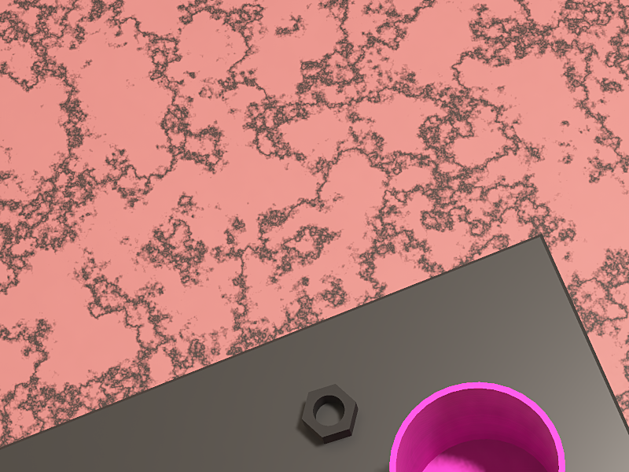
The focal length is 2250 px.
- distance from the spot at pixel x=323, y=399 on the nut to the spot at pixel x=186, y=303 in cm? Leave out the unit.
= 100.2
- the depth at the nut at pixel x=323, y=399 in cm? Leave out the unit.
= 118
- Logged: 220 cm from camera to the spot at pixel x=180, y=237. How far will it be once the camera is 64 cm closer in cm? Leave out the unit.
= 156
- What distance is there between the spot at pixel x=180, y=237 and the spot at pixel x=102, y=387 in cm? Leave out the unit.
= 16.7
